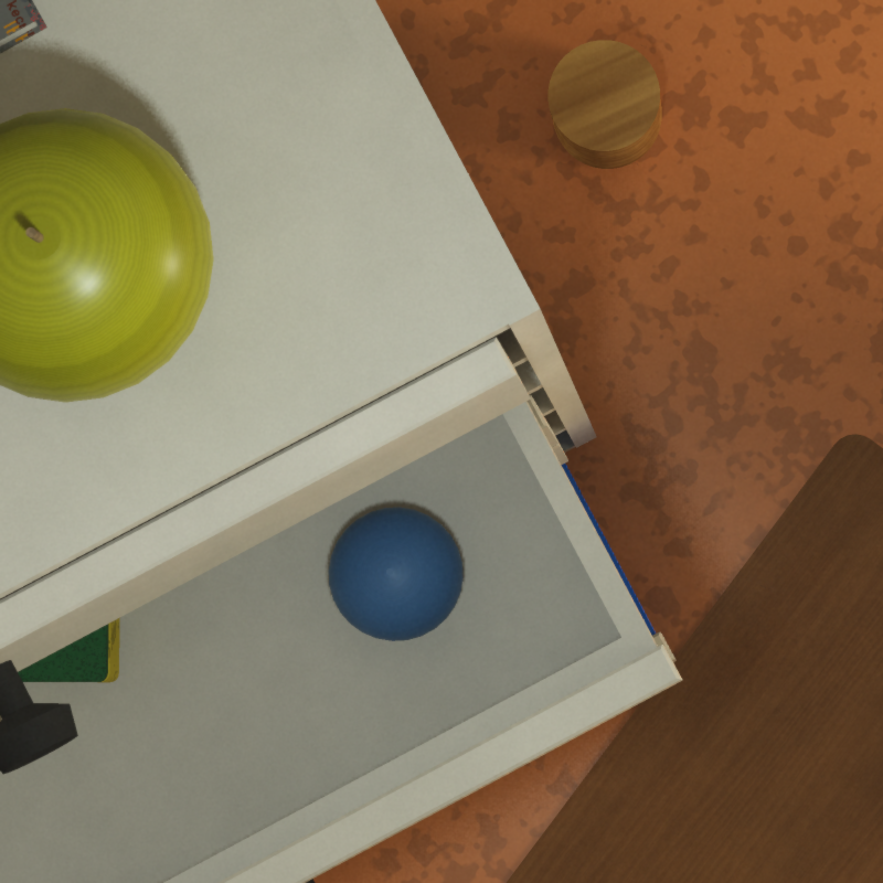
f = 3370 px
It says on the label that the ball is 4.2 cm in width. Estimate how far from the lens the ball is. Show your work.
True size = 4.2 cm (as stated)
Edges: (348, 621), (442, 526)
Size in pixels = √((442 - 348)² + (621 - 526)²) = 134 px
Depth = focal length · true size / size in pixels = 3370 · 4.2 / 134 = 105.6 cm
